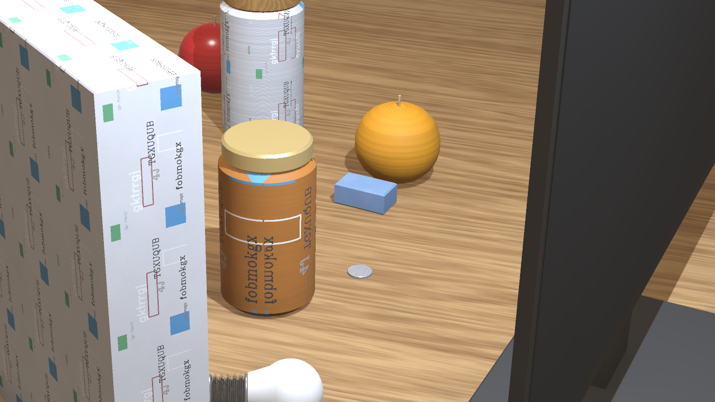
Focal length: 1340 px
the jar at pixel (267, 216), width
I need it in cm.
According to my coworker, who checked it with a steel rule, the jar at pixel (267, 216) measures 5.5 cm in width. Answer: 5.5 centimetres
